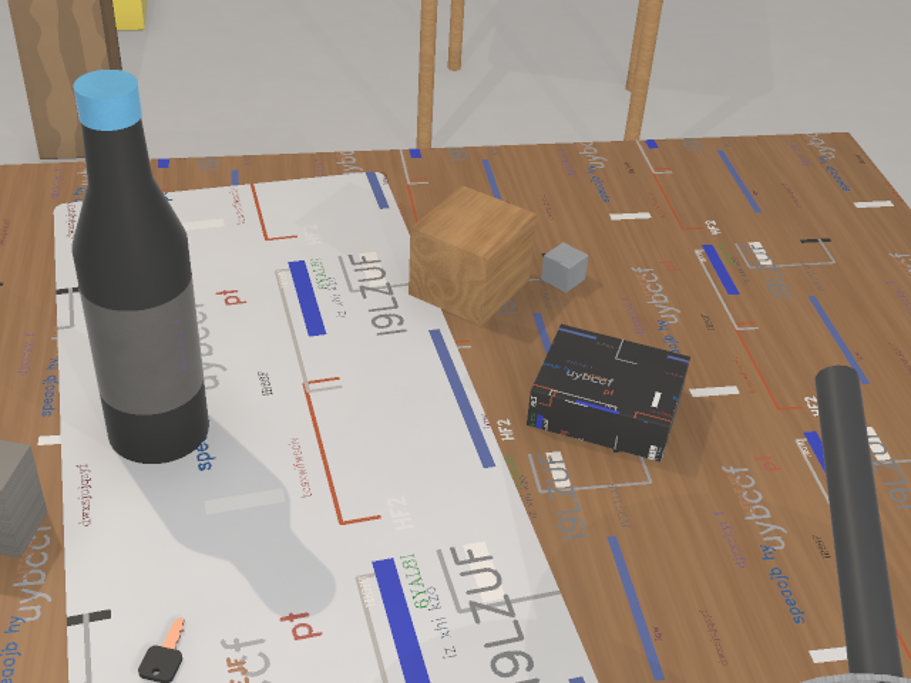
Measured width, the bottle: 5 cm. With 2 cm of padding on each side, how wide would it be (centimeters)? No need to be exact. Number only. 9
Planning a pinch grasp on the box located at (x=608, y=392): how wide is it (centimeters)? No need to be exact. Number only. 7
